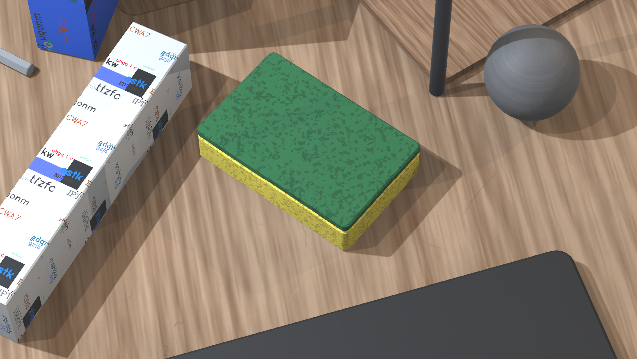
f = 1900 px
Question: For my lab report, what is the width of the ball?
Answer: It measures about 5.6 cm.

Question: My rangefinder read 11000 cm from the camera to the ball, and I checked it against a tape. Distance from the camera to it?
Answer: That 11000 cm doesn't fit this picture. I'd estimate 109 cm.

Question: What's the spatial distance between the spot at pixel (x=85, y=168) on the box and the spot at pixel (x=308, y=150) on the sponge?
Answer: About 12.8 cm apart.

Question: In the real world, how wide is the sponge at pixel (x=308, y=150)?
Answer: I'd estimate 7.6 cm.

